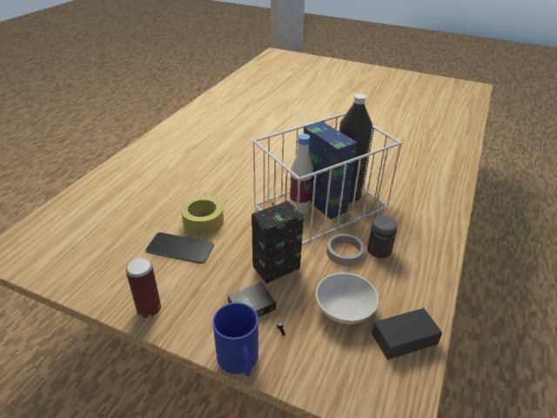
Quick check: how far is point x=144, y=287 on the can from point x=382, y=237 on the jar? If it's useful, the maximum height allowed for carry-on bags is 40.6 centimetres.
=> 55.9 centimetres
